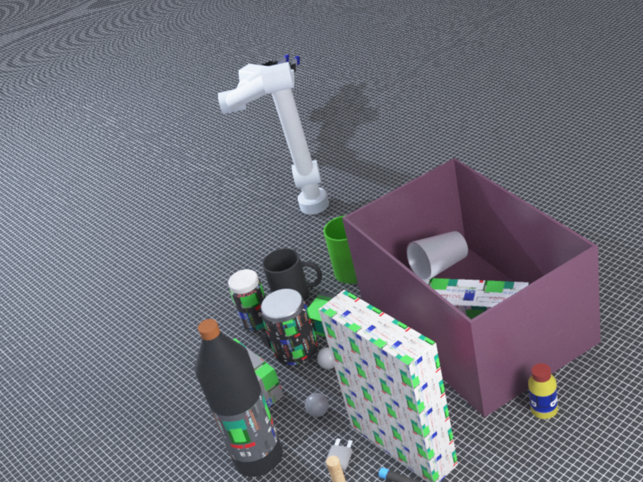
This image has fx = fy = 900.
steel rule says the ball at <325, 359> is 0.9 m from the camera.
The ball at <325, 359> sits 0.9 m from the camera.
